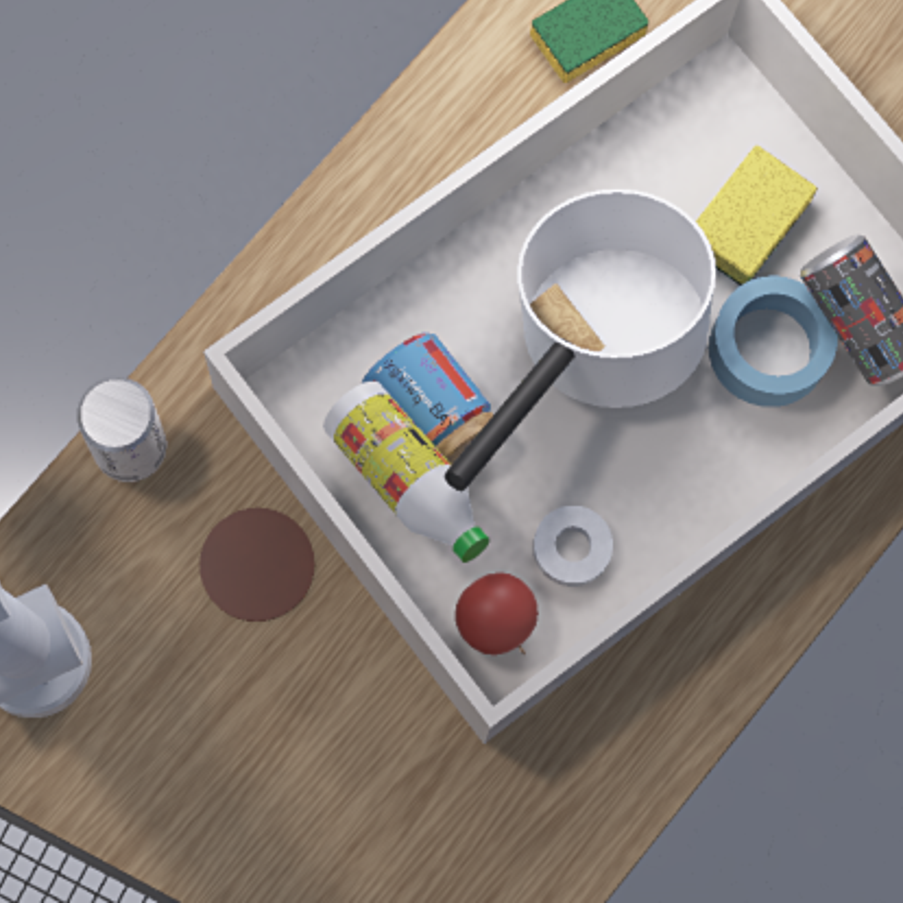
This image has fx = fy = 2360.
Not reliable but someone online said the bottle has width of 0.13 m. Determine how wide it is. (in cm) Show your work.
Depth: about 198.0 cm
Opposite edges: (384, 498), (437, 452)
Size in the image = sqrt((437 - 384)^2 + (498 - 452)^2) = 70 px
True size = depth * size in the image / focal length = 198.0 * 70 / 2360 = 5.9 cm
